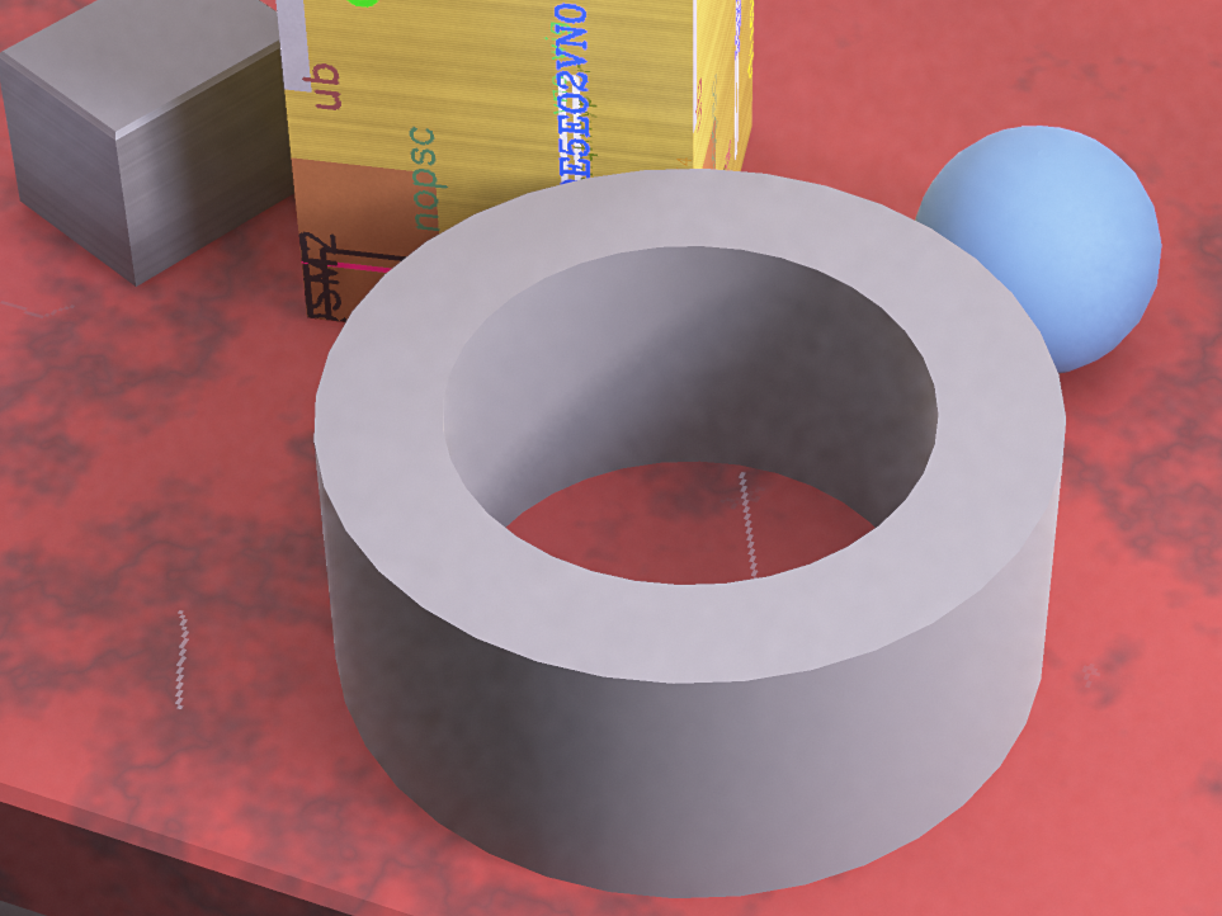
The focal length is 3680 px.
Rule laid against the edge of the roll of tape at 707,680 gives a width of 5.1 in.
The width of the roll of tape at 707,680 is 5.1 in.
